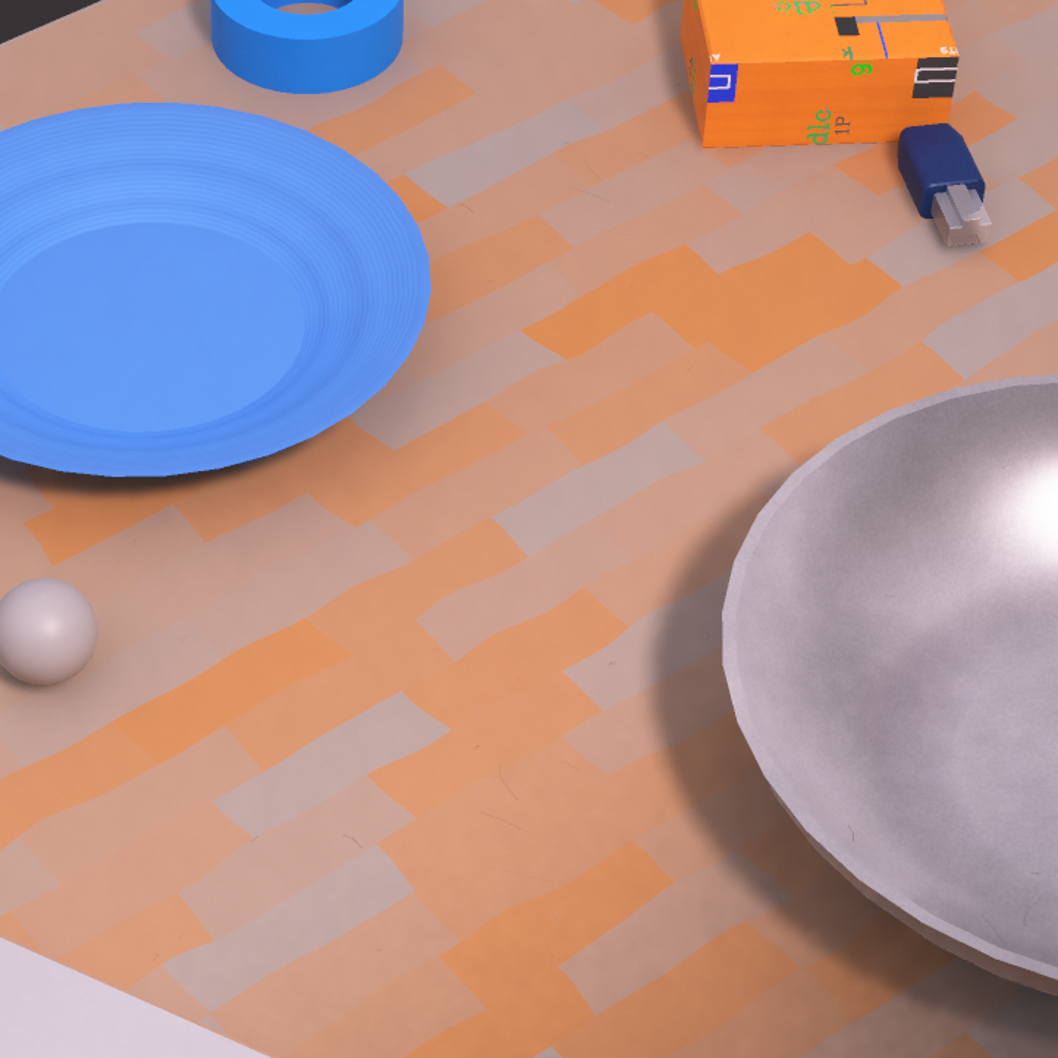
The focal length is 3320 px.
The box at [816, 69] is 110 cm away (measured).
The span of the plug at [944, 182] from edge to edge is 2.4 cm.
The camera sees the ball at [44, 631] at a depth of 92.9 cm.
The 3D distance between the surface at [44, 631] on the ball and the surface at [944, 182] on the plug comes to 35.3 cm.
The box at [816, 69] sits 110 cm from the camera.
